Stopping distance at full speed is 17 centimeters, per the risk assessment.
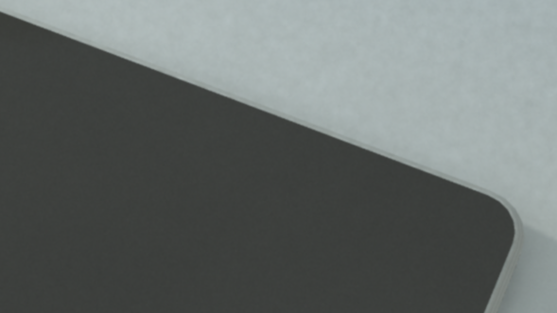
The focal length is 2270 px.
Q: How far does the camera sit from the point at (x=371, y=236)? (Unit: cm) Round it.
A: 43
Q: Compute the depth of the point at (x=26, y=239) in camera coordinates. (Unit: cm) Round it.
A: 43
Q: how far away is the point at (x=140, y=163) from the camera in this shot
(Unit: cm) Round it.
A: 44
